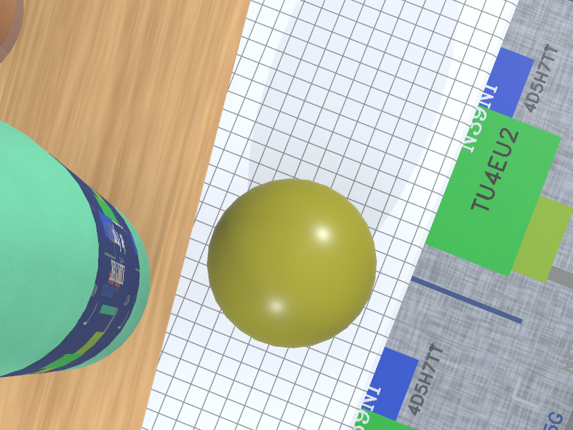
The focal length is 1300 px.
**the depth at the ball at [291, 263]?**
Roughly 0.48 meters from the viewpoint.

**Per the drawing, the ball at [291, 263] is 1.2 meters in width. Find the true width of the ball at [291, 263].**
That 1.2 meters doesn't fit this picture. I'd estimate 0.065 meters.

